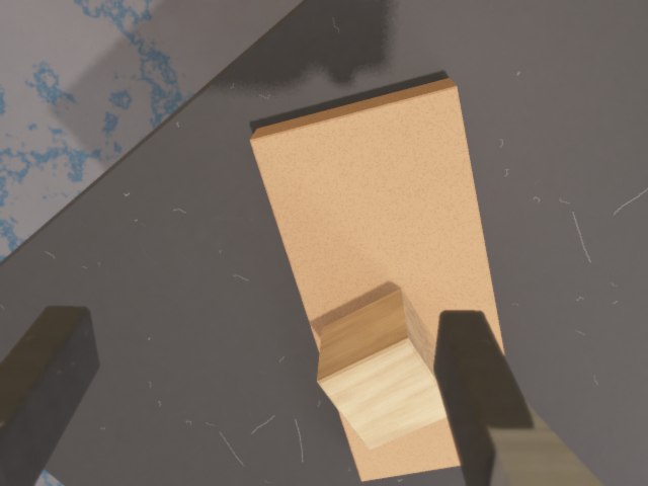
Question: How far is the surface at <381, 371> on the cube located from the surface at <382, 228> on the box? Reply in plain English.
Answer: My estimate is 3 in.

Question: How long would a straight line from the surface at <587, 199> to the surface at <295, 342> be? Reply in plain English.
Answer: It's about 7 in.

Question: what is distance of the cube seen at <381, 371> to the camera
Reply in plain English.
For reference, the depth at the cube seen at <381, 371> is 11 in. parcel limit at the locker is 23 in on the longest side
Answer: 11 in.

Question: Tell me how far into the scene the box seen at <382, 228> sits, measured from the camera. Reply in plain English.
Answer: That's 12 in.

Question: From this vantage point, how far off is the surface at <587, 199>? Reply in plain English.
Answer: The depth is 13 in.

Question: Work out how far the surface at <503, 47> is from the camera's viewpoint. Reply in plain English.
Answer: Depth: 11 in.

